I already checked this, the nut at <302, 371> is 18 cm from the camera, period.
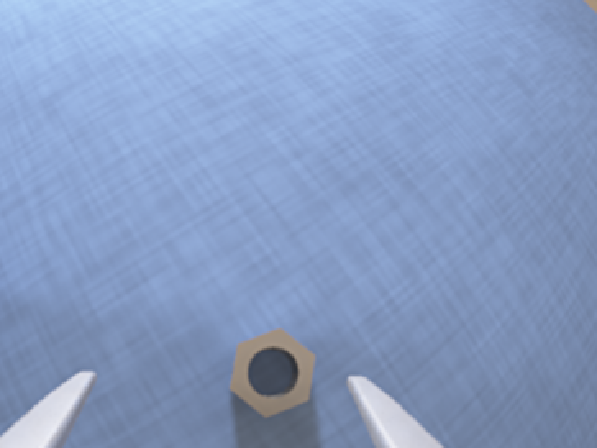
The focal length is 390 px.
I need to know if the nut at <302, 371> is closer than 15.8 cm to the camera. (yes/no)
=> No.
